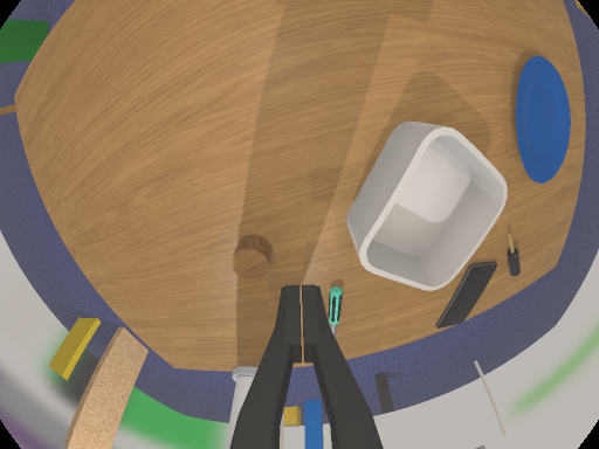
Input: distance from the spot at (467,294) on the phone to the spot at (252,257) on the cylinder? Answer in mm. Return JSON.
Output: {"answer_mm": 351}
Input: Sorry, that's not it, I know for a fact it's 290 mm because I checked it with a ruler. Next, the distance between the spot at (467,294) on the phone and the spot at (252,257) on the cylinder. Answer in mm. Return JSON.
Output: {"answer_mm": 290}
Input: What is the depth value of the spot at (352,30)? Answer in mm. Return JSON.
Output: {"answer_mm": 118}
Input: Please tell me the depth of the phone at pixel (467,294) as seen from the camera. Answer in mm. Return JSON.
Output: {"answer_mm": 240}
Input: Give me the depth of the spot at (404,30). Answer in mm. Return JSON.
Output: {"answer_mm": 114}
